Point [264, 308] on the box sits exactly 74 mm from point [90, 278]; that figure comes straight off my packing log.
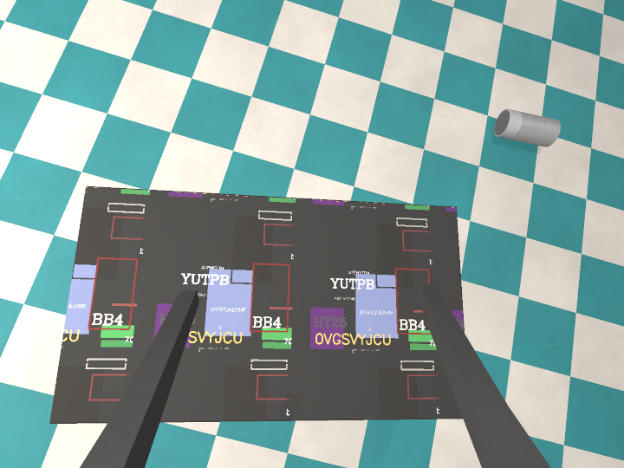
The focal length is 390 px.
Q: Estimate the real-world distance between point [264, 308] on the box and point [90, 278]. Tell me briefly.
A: A straight line from point [264, 308] on the box to point [90, 278] would be 74 mm long.
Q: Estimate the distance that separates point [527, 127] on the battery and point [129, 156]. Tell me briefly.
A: A straight line from point [527, 127] on the battery to point [129, 156] would be 271 mm long.
